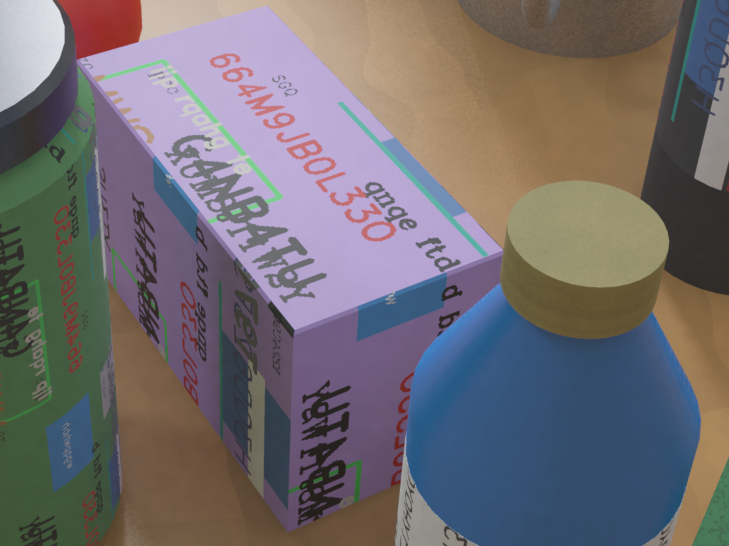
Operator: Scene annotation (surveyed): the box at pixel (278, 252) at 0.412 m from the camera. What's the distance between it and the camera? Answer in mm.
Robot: 412
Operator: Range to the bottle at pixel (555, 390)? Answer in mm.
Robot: 310
